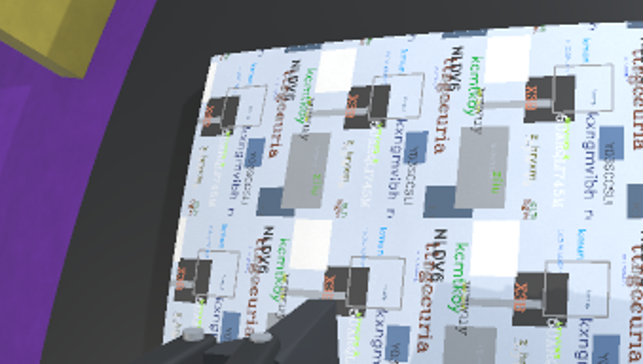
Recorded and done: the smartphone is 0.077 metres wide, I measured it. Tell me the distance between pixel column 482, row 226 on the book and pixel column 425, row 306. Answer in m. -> ~0.028 metres
